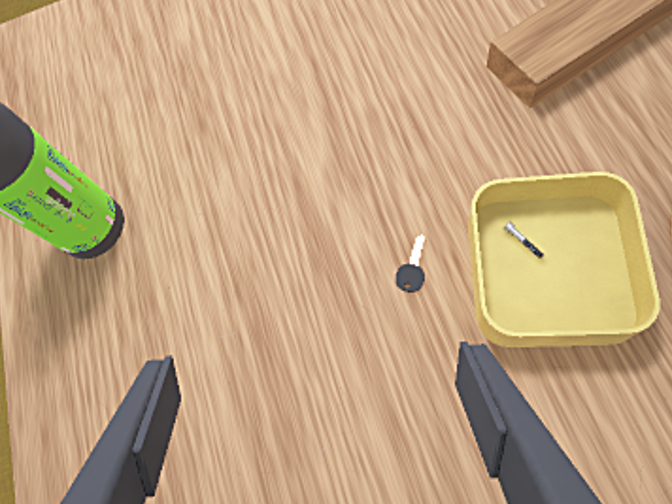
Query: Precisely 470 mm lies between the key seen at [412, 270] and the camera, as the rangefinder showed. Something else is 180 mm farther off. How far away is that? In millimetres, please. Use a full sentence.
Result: That would be 650 mm.
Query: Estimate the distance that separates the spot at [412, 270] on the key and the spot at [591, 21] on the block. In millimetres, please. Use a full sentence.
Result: A string stretched from the spot at [412, 270] on the key to the spot at [591, 21] on the block would measure 286 mm.
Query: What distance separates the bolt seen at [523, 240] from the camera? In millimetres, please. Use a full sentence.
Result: The bolt seen at [523, 240] is at a depth of 459 mm.
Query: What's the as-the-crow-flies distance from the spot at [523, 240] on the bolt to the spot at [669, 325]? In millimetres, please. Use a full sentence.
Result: The 3D distance between the spot at [523, 240] on the bolt and the spot at [669, 325] comes to 129 mm.
